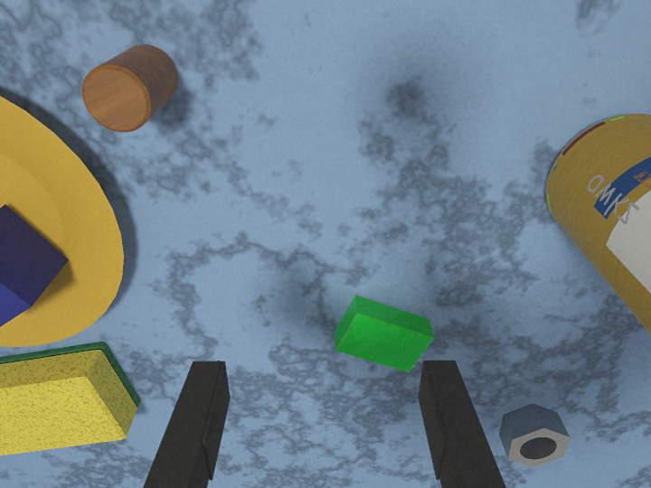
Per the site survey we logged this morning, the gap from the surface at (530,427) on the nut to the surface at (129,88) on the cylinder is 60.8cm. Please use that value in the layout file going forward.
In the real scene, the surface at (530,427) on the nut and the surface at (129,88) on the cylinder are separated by 60.8cm, point to point.
